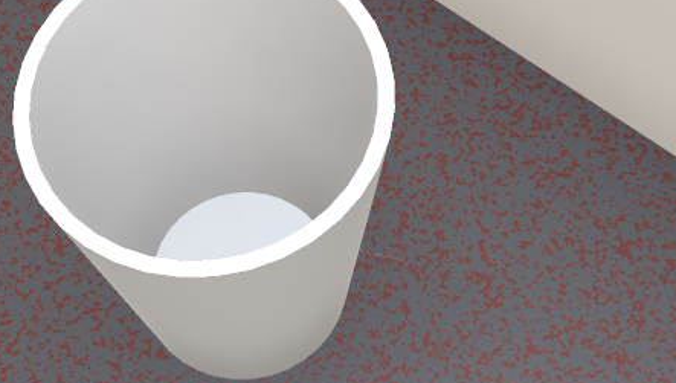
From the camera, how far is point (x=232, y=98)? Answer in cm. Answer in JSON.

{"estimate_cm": 32.2}

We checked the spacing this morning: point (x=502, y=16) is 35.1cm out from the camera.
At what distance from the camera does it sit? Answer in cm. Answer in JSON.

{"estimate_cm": 35.1}

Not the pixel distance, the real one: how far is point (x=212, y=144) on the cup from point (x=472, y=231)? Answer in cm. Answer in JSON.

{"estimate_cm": 6.5}

